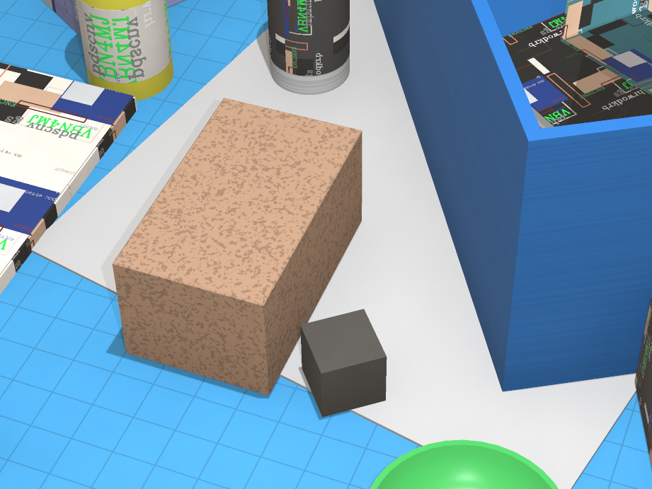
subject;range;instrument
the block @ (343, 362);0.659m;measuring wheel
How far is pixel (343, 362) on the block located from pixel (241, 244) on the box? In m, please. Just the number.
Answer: 0.068
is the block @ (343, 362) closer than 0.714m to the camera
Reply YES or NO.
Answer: YES
